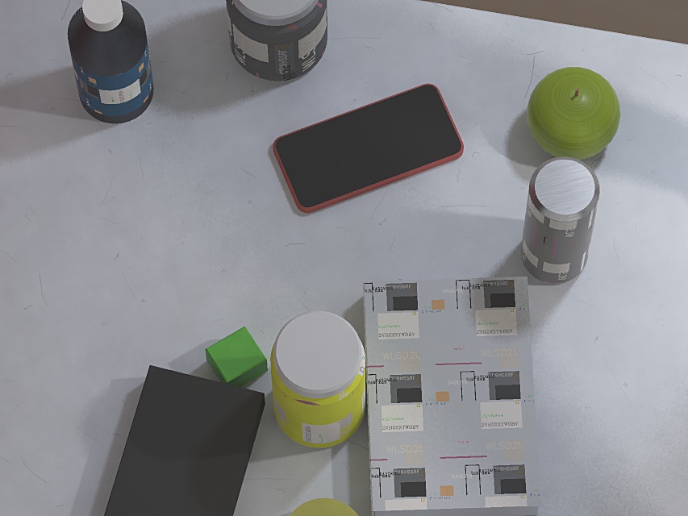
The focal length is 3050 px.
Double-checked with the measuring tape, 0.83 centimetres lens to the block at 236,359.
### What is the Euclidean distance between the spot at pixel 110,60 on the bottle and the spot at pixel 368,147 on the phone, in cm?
About 22 centimetres

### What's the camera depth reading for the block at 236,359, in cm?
About 235 centimetres, going by the photo. Is 0.83 centimetres a typo?

